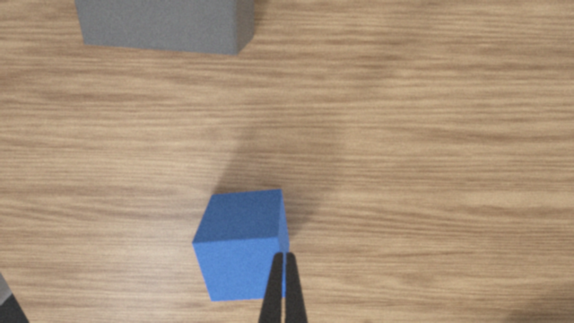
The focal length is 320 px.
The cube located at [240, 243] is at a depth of 5.7 inches.
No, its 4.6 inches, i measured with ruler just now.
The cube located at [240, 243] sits 4.6 inches from the camera.
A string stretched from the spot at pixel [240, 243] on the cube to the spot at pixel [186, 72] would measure 2.7 inches.
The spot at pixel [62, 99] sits 5 inches from the camera.
